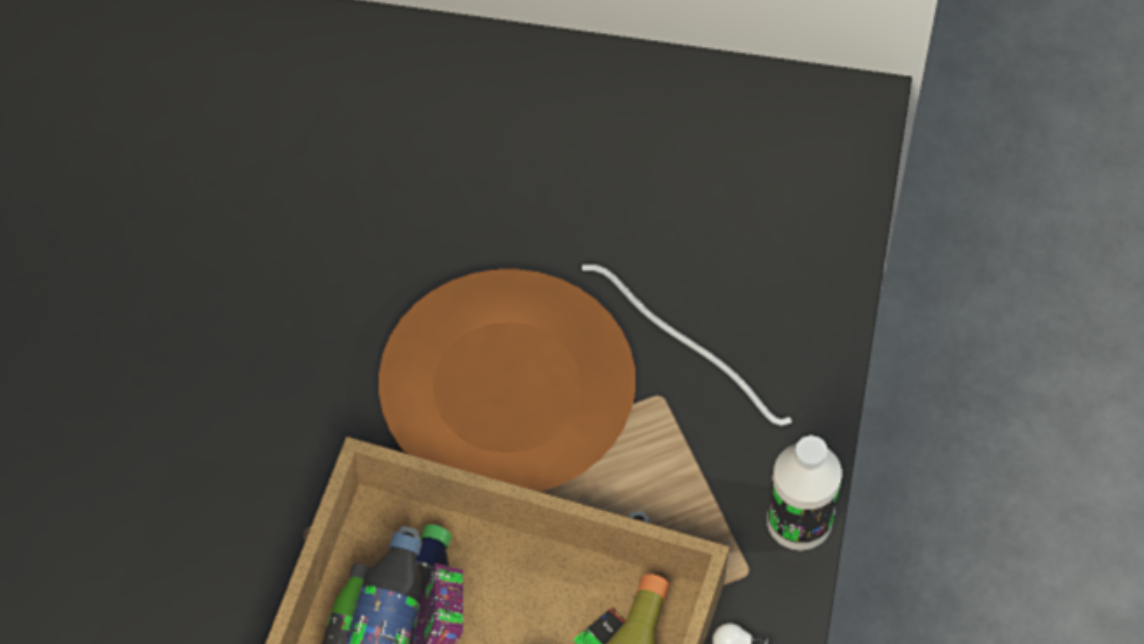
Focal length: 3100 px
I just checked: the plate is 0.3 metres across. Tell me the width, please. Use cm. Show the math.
Actual span ≈ 30.0 cm (from the question)
There's nothing to calculate: the width is 30.0 cm.
